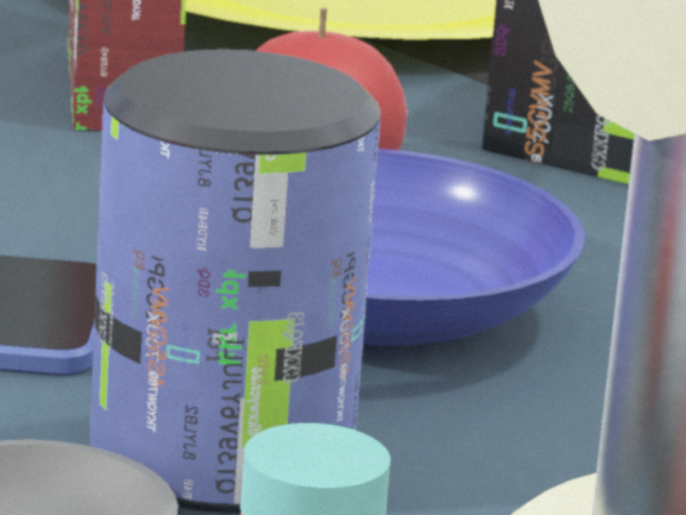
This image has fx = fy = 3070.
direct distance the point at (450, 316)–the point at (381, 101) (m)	0.138
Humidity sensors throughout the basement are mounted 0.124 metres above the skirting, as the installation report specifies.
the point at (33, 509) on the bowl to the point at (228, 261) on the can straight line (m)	0.086
